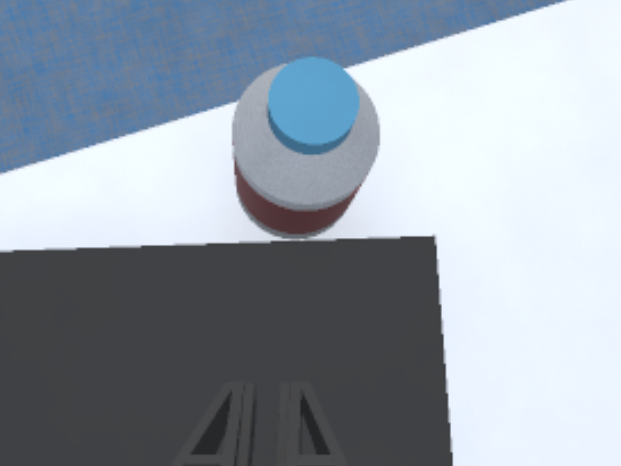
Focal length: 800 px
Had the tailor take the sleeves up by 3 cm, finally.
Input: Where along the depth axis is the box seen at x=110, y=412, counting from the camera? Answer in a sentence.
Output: The distance from the camera to the box seen at x=110, y=412 is 27.5 cm.
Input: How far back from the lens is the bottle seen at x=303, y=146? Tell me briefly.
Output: The depth at the bottle seen at x=303, y=146 is 26.3 cm.
